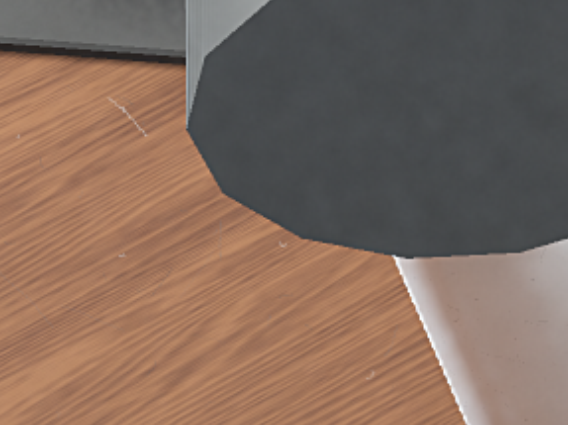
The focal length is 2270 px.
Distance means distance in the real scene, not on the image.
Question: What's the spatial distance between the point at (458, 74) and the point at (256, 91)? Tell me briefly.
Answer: My estimate is 3.5 cm.

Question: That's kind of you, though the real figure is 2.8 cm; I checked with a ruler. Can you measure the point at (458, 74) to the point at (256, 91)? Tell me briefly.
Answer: It's 2.8 cm, as stated.

